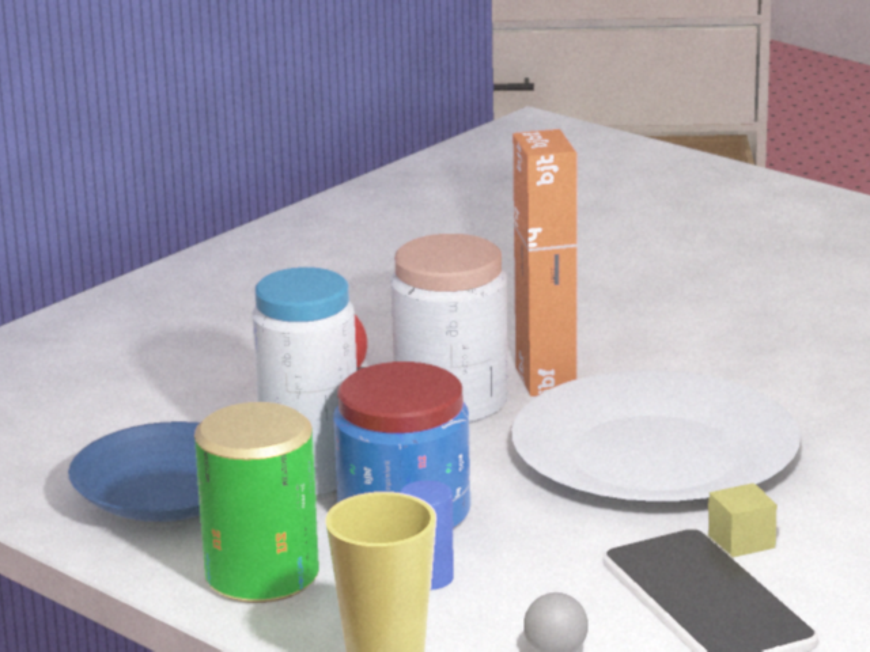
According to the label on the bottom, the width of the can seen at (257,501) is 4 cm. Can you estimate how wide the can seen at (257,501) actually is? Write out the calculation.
Physical size ~ 4.0 cm (your figure)
There's nothing to calculate: the width is 4.0 cm.
